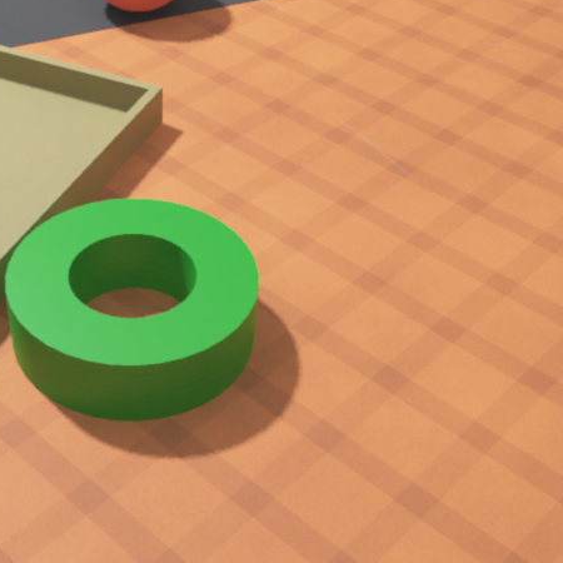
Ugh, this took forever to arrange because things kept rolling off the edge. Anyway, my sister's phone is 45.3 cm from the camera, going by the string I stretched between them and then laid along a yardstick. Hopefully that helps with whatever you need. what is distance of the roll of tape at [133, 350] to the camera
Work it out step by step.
Actual span ~ 6.0 cm
Edges: (8, 309), (257, 309)
Apparent span = 257 - 8 = 249 px
Focal length ~ 1030 px
Depth = focal length * actual span / apparent span = 1030 * 6.0 / 249 = 24.8 cm
